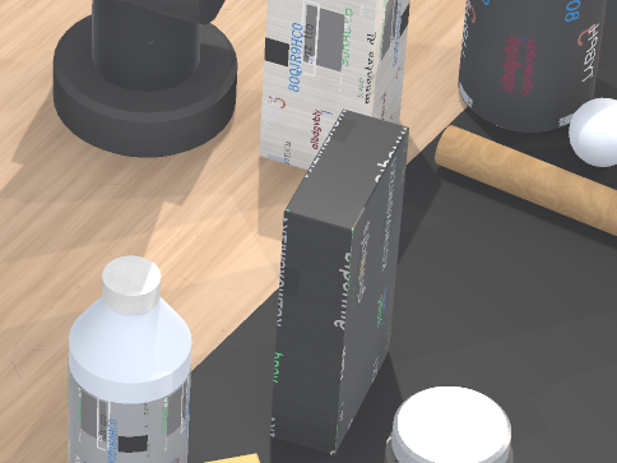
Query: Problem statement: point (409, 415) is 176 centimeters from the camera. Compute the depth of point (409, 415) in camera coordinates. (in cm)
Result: 176
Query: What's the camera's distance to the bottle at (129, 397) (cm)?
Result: 184
